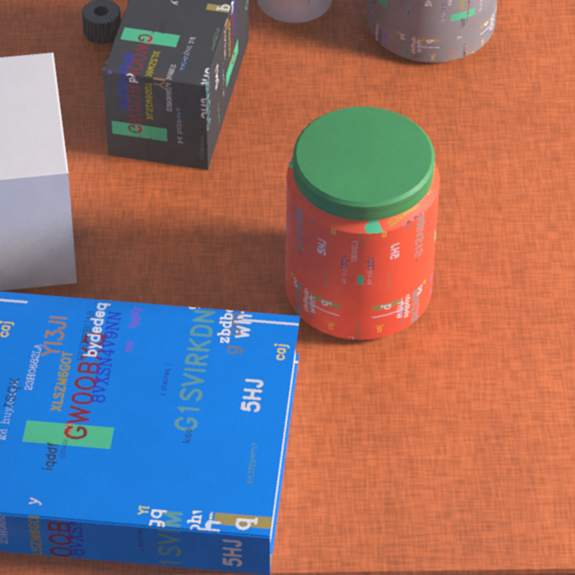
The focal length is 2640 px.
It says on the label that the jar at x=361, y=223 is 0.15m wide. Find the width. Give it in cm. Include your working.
Physical size = 15.0 cm (given)
No estimate is needed, so the answer is 15.0 cm.
